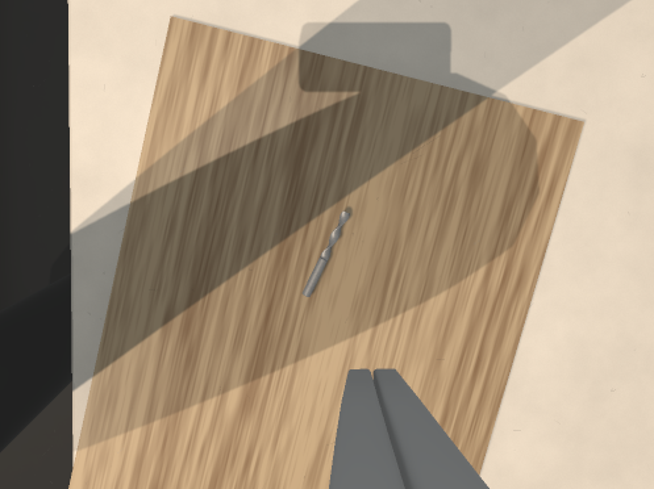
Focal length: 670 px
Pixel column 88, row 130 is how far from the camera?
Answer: roughly 43.6 cm
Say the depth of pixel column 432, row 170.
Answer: roughly 44.4 cm
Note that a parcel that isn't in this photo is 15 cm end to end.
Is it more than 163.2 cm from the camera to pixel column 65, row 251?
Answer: no
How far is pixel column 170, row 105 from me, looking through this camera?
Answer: roughly 43.3 cm
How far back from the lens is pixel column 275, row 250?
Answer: roughly 44.9 cm
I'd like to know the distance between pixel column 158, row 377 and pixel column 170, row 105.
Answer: roughly 18.4 cm
